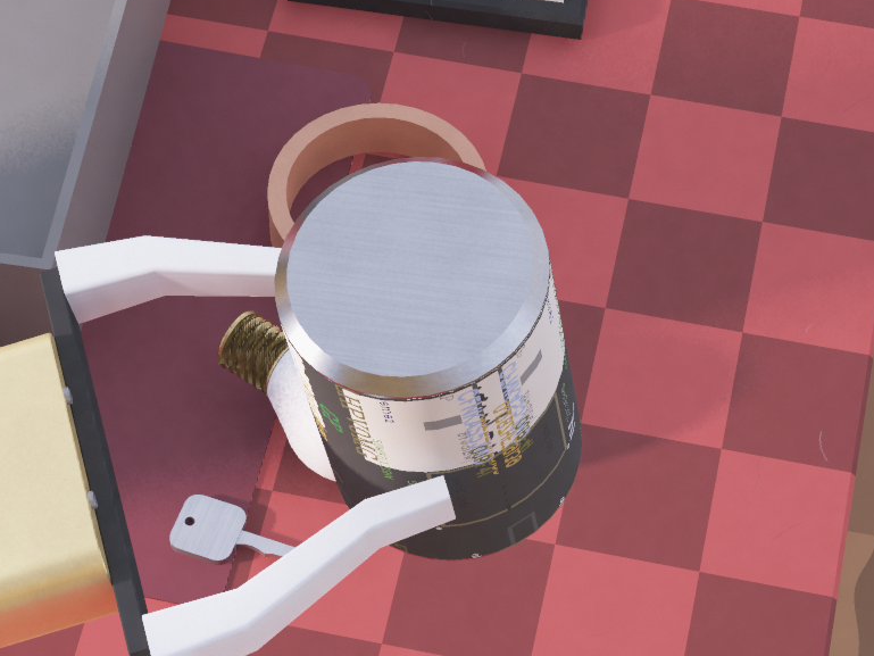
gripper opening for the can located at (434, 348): 7.1 cm
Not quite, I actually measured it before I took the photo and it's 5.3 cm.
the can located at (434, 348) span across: 5.3 cm
